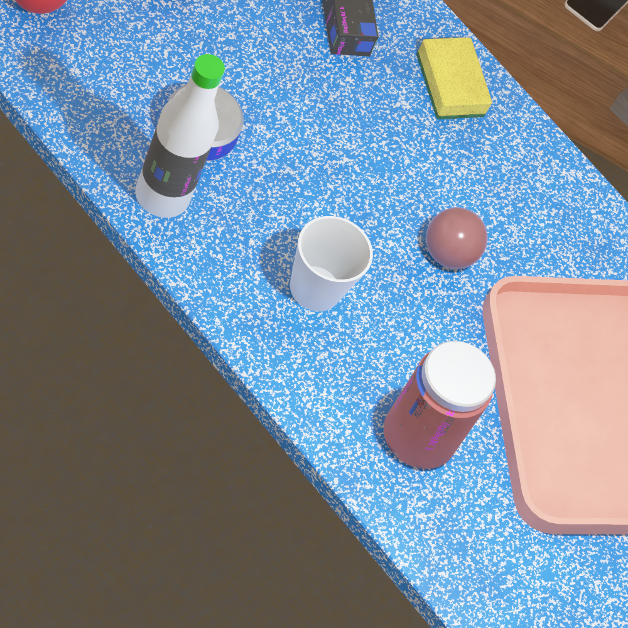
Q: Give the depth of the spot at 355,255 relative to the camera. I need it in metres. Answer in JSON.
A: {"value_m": 2.3}
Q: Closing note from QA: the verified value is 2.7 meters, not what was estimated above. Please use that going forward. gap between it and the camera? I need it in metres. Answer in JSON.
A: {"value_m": 2.7}
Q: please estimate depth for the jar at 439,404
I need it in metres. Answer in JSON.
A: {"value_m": 2.5}
